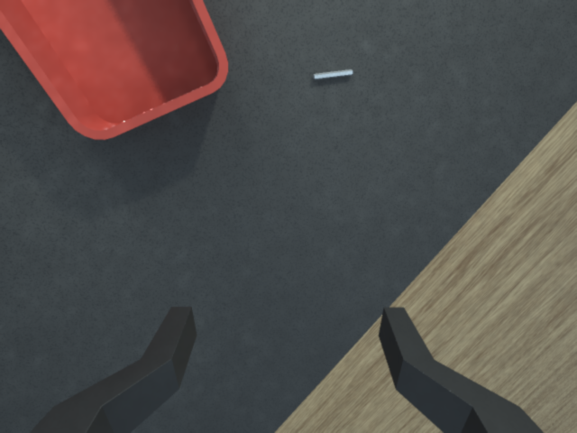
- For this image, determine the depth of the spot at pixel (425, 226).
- 41.9 centimeters
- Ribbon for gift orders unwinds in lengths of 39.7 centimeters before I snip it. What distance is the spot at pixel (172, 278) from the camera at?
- 35.9 centimeters
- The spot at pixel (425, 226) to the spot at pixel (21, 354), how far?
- 51.4 centimeters
